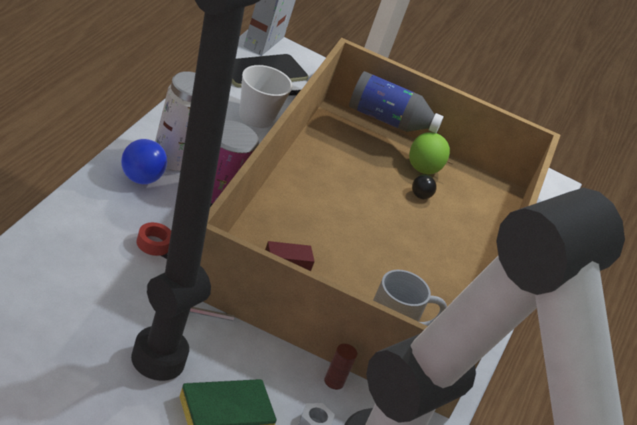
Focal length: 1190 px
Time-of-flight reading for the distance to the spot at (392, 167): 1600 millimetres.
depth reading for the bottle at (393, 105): 1573 millimetres
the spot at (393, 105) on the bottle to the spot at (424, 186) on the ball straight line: 119 millimetres
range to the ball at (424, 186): 1541 millimetres
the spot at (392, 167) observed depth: 1600 millimetres
